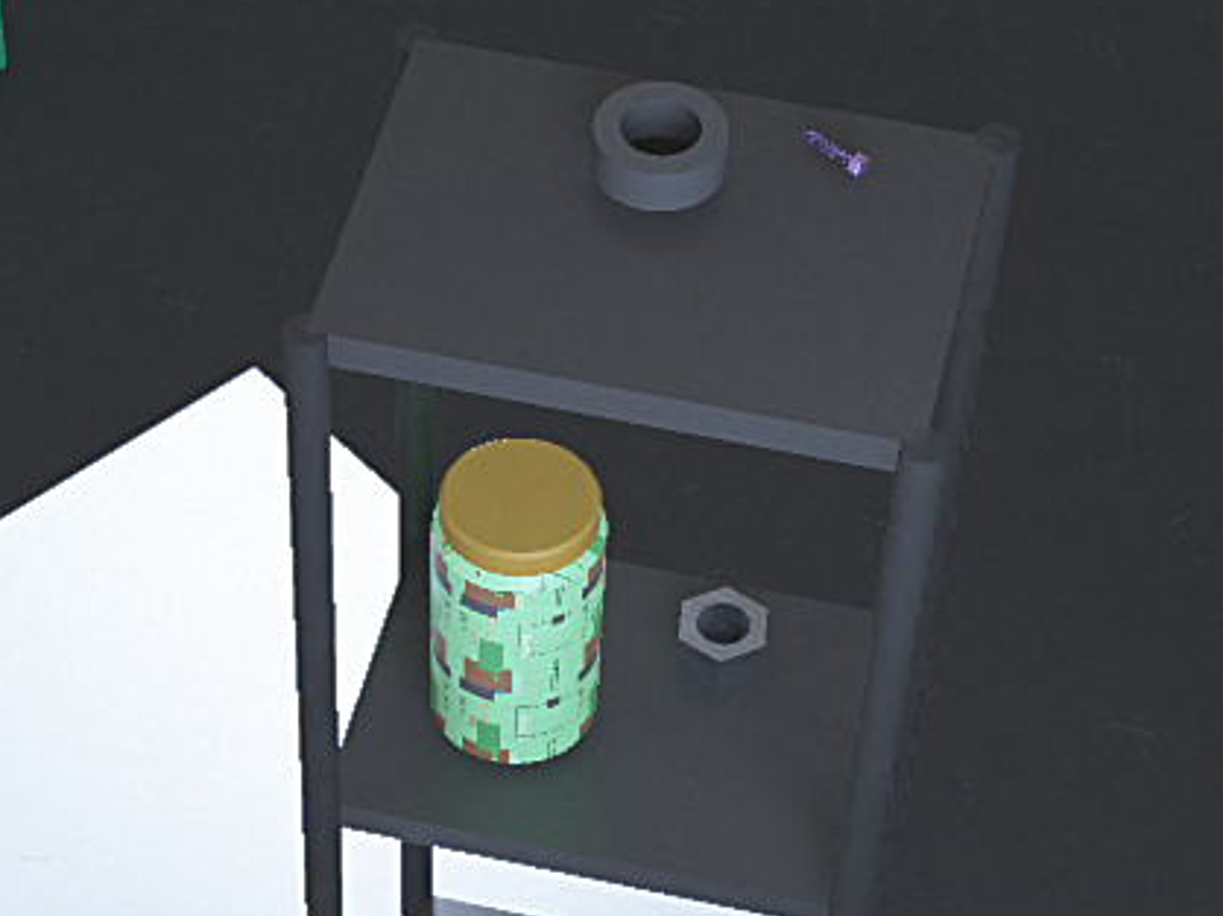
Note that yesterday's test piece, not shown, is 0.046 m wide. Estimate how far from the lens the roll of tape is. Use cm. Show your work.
Physical size ≈ 5.2 cm
Edges: (592, 146), (727, 146)
Size in pixels = 727 − 592 = 135 px
Focal length ≈ 3740 px
Depth = focal length × physical size / size in pixels = 3740 × 5.2 / 135 = 144.1 cm
